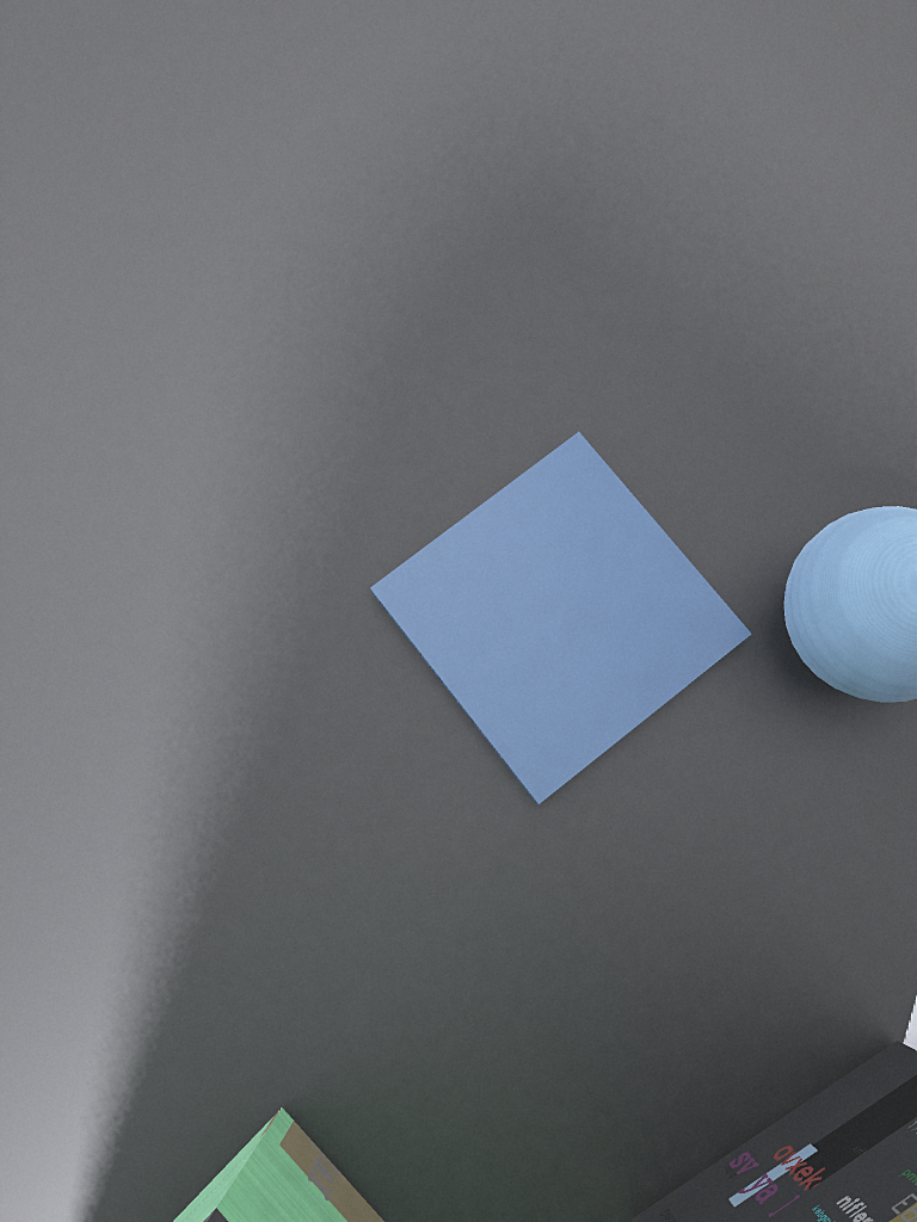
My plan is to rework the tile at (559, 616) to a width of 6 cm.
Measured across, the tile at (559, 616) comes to 5 cm.
